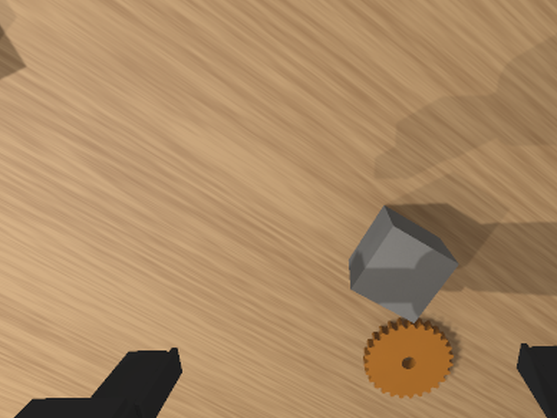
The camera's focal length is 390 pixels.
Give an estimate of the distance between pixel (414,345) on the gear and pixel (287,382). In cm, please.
7.9 cm
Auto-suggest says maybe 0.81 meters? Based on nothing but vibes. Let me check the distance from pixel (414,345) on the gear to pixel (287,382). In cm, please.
7.9 cm
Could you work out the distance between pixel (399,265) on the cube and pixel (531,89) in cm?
10 cm
